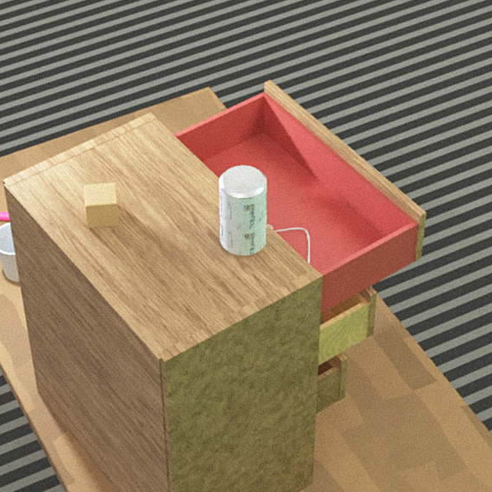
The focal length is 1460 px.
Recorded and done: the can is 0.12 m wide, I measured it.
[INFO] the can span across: 0.12 m
